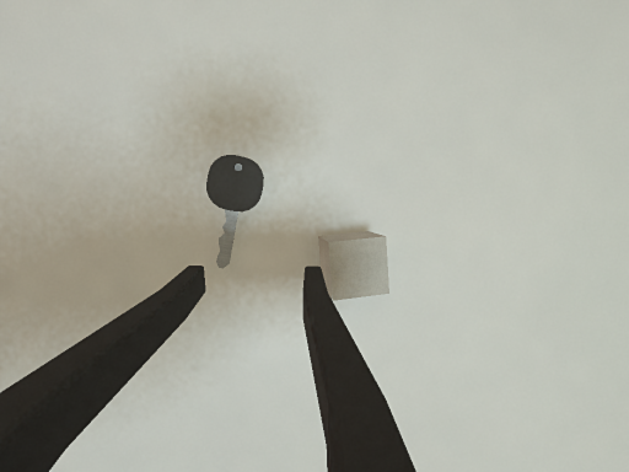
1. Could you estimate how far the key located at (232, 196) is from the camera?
Approx. 7.1 inches
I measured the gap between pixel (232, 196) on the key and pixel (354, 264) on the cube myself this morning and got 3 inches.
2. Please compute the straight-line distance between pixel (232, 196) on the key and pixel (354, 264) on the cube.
3 inches
